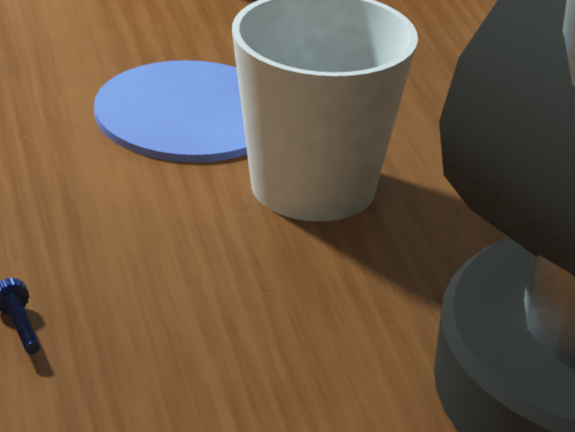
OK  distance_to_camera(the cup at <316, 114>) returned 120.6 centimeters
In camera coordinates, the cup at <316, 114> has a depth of 120.6 centimeters.
